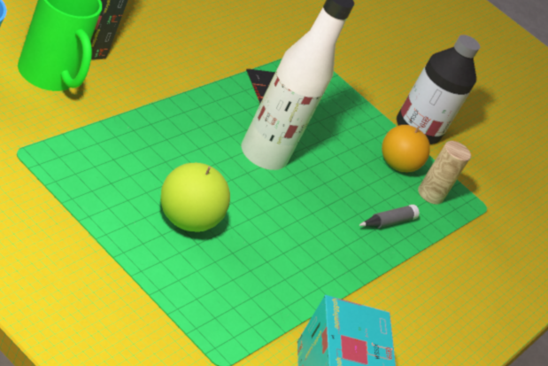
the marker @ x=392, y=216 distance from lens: 1.4 m
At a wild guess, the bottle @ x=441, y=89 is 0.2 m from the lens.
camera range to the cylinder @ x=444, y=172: 1.5 m
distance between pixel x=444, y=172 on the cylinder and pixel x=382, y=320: 0.3 m
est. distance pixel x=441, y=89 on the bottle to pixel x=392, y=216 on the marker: 0.2 m
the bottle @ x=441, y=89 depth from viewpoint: 1.6 m
